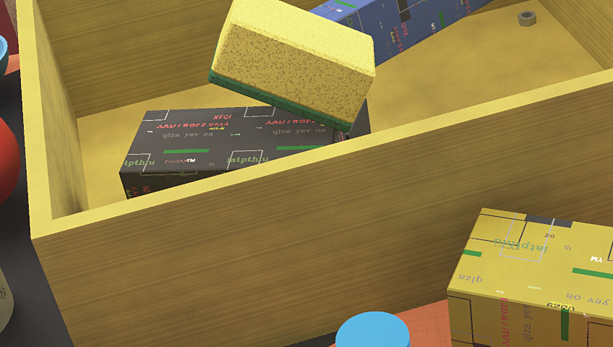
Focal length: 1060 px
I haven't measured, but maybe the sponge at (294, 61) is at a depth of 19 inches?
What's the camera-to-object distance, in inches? 23.2 inches.
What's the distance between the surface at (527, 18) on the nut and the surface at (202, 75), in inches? 10.1 inches.
